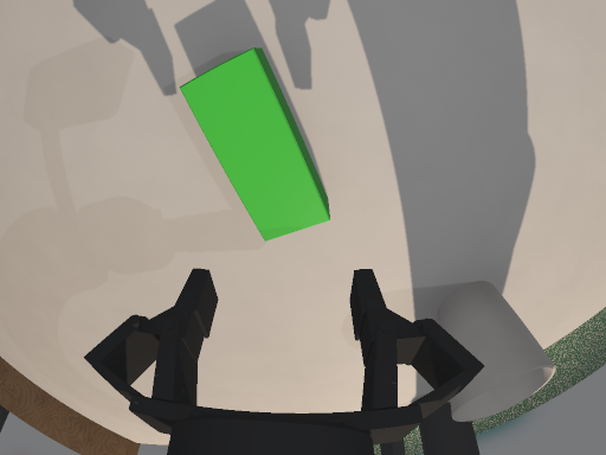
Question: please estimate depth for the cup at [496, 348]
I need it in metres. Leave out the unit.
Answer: 0.15

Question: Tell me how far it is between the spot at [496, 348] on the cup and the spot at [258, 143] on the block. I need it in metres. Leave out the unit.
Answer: 0.19

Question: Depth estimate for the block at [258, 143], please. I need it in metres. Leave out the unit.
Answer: 0.13

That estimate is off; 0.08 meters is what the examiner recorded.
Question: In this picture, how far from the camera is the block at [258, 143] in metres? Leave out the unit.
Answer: 0.08

